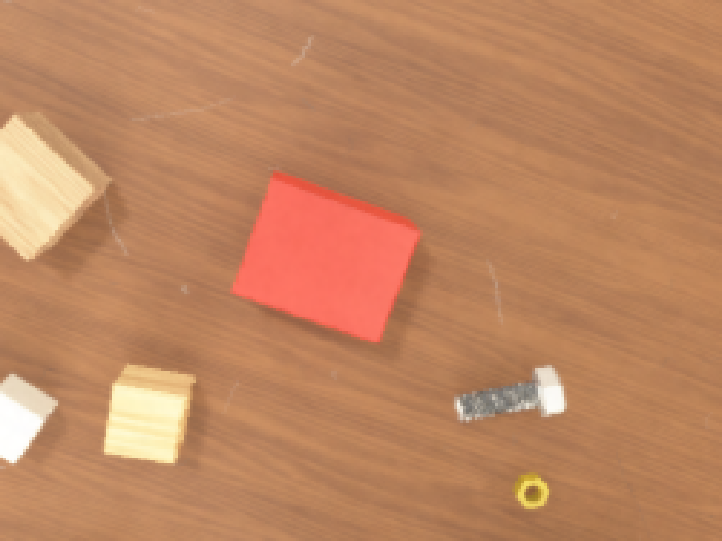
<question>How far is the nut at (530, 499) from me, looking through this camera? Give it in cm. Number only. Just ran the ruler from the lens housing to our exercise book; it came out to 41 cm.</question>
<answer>40.3</answer>
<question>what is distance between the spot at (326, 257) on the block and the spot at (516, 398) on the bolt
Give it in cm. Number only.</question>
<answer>10.7</answer>
